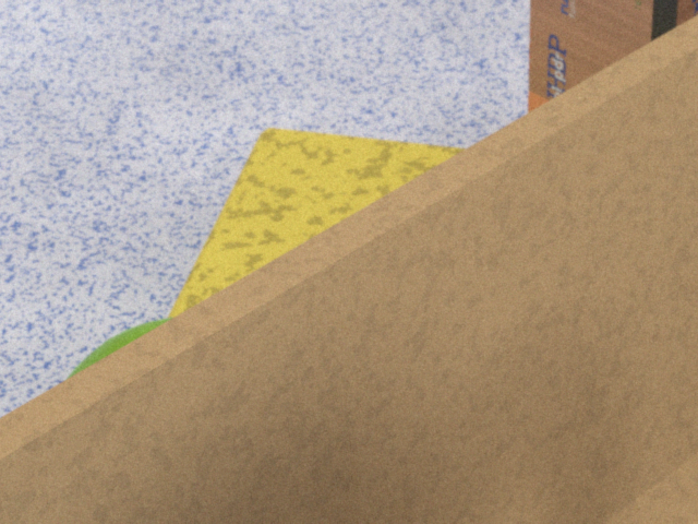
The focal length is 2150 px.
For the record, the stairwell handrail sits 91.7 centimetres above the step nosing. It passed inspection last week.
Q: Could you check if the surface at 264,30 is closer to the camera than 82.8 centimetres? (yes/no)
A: Yes.
